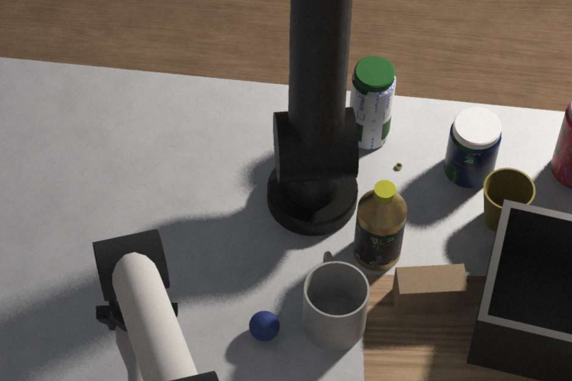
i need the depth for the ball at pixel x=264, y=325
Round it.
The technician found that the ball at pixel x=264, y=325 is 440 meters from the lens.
About 2 meters, going by the photo. Is 440 meters a typo?

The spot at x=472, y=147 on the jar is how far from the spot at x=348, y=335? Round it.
About 0.3 meters apart.

